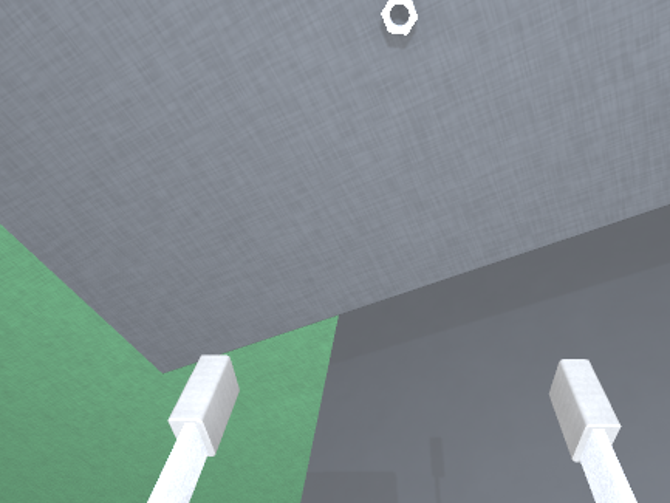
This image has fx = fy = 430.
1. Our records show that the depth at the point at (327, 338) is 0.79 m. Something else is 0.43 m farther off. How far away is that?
1.22 m.
